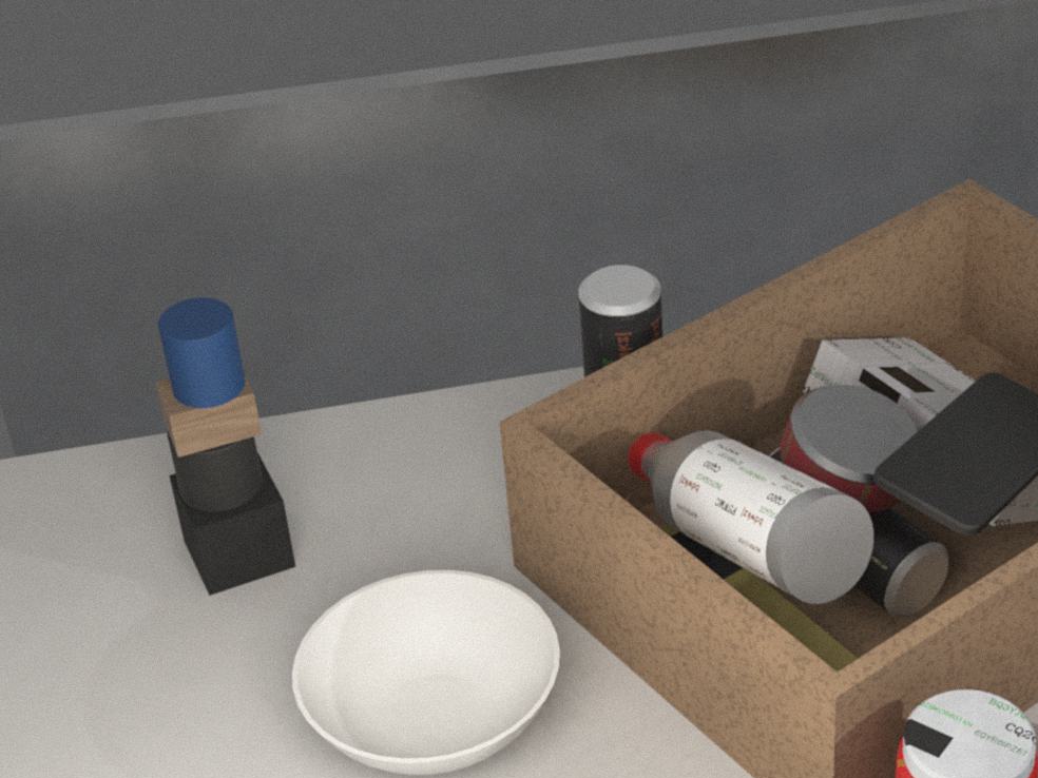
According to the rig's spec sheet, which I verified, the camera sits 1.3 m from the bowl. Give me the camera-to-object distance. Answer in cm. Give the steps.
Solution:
Distance ≈ 130.0 cm (as stated)
So the depth is 130.0 cm.
